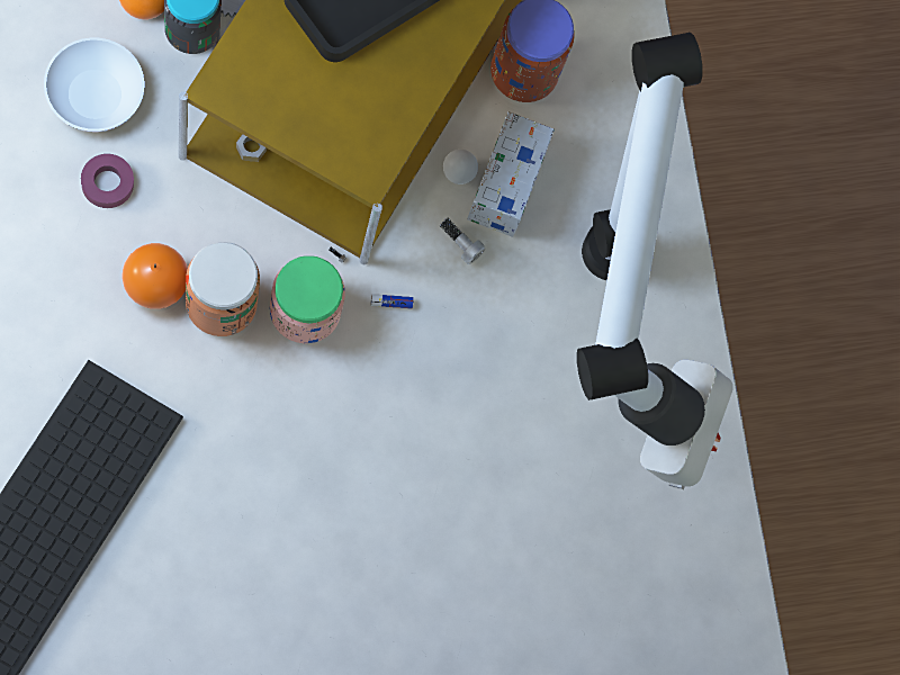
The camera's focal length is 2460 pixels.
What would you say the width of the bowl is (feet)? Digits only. 0.4
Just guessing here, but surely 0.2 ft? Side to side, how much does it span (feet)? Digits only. 0.4
